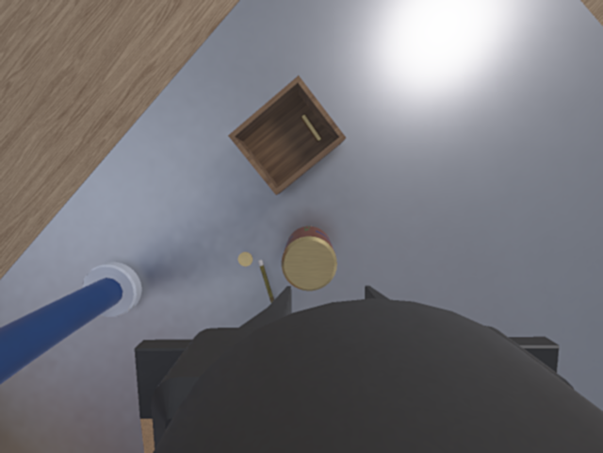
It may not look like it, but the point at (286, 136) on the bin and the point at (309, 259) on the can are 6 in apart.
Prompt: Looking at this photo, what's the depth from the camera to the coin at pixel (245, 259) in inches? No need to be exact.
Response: 16

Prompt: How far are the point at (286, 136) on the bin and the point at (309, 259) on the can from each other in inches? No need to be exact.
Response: 6

